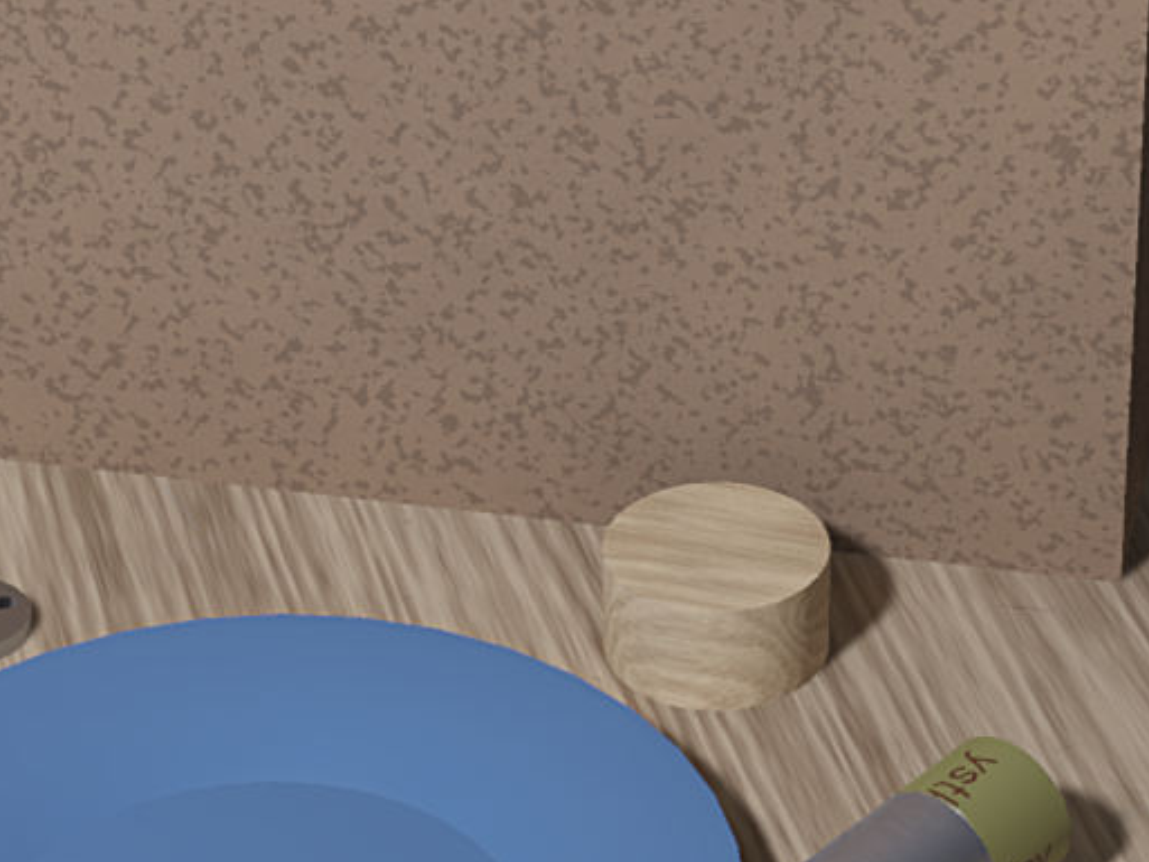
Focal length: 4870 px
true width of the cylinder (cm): 4
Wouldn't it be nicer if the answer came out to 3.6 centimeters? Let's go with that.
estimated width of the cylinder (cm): 4
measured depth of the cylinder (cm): 86.2
